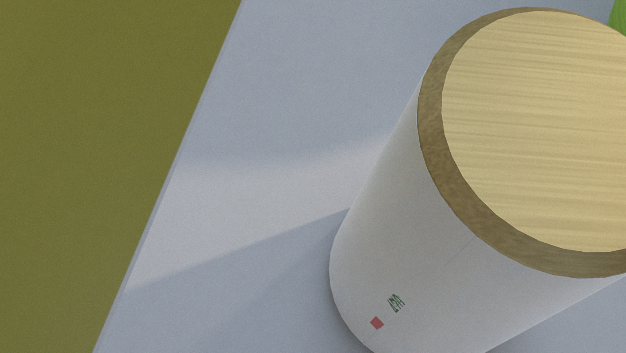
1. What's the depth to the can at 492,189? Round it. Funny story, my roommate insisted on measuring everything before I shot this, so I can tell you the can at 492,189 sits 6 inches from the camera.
6 inches.
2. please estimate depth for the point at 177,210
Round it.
10 inches.
